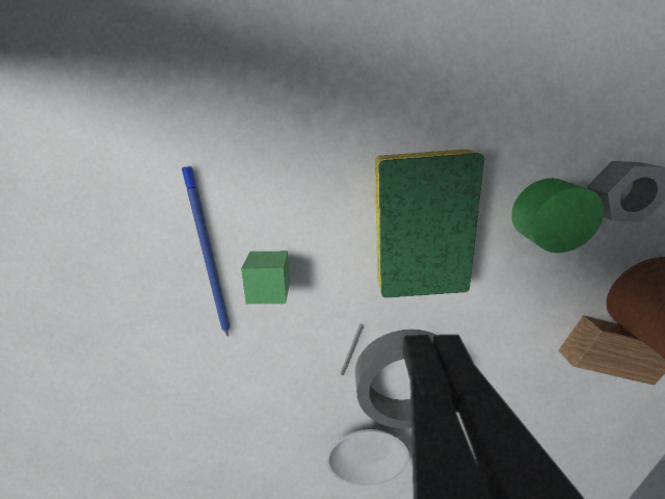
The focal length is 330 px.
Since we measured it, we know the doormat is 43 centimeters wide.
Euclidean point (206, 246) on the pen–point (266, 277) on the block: 5.5 centimeters
